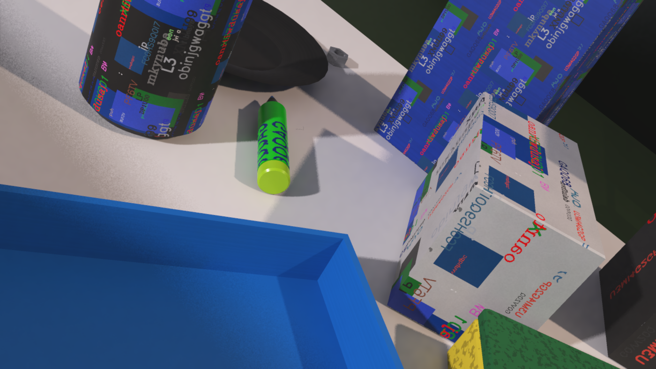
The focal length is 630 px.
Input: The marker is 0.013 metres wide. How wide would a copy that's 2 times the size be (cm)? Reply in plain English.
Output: Going by the figure you gave, it's 2.6 centimeters.
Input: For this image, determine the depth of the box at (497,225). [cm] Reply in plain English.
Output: The z-distance from the camera to the box at (497,225) is 21.3 centimeters.
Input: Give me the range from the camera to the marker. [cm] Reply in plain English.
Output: The camera depth at the marker is 26.7 centimeters.
